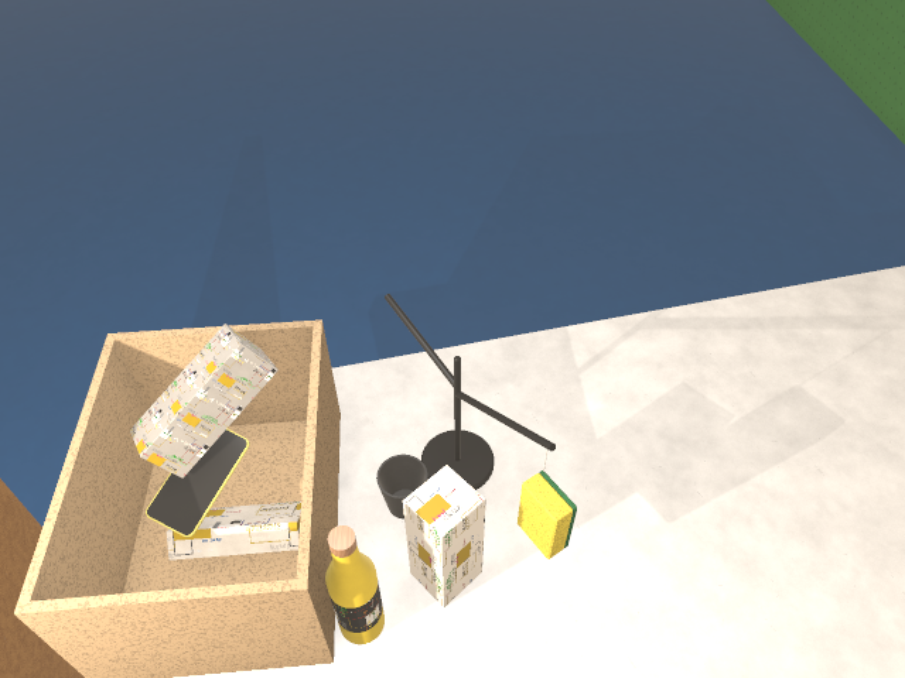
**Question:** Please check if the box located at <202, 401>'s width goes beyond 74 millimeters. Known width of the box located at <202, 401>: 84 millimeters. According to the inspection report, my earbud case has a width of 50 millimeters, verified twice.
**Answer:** Yes

